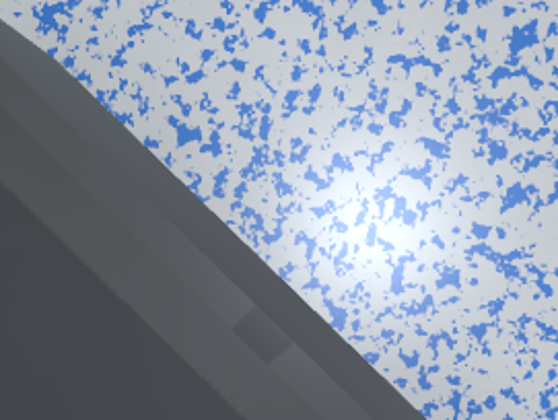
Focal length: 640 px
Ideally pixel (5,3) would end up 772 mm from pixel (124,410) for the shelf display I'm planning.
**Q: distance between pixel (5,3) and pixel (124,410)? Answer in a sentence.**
As the crow flies, pixel (5,3) to pixel (124,410) is 129 mm.

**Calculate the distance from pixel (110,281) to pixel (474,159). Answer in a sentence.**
From pixel (110,281) to pixel (474,159) it is 115 mm.

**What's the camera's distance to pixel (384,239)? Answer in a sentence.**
Pixel (384,239) has a depth from the camera of 192 mm.

